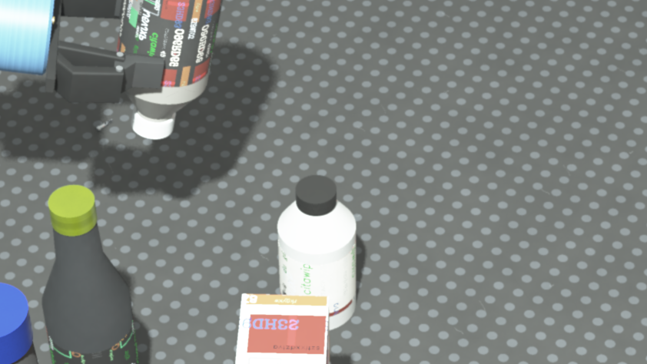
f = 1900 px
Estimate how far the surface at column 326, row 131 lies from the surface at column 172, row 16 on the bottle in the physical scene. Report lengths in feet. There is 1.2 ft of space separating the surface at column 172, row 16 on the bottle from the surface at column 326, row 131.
Between the surface at column 172, row 16 on the bottle and the surface at column 326, row 131, the distance is 1.2 ft.
